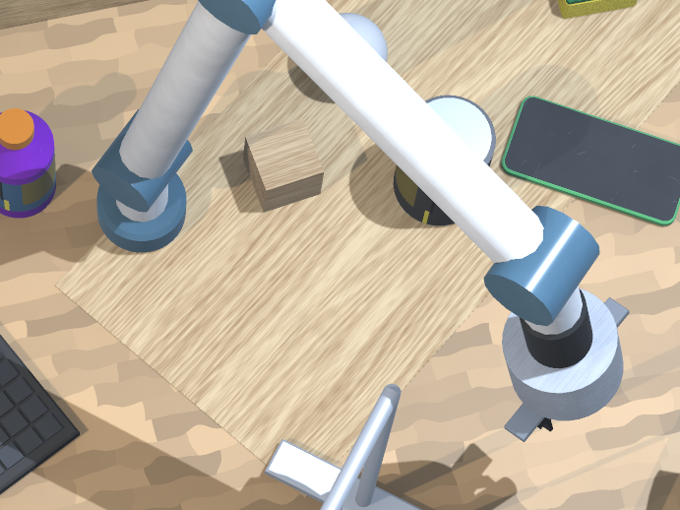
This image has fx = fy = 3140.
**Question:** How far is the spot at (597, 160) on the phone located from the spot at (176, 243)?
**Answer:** Roughly 0.36 m

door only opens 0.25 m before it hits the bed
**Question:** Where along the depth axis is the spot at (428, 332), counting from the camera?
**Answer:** Roughly 2.55 m

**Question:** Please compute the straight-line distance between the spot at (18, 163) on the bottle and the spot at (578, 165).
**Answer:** Roughly 0.47 m

